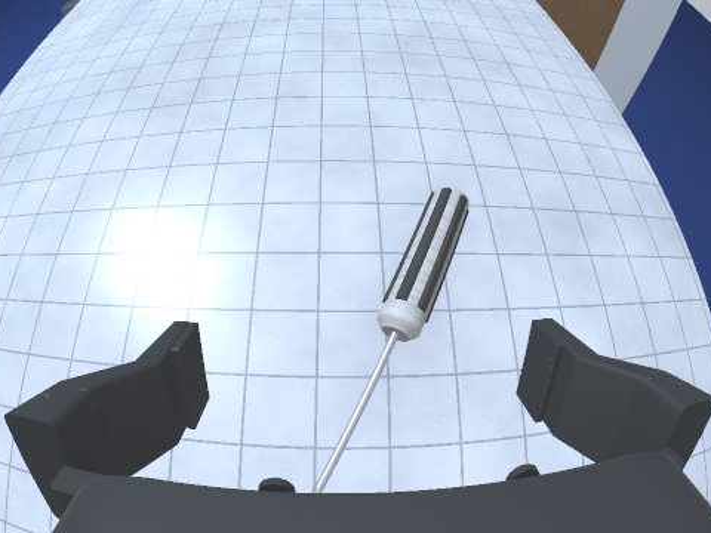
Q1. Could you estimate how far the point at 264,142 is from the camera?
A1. Estimated at 0.202m.

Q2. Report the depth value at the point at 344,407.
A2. I'd estimate 0.141m.

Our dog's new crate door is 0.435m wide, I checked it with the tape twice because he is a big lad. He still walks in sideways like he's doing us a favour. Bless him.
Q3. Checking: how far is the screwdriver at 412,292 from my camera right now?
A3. Close to 0.146m.

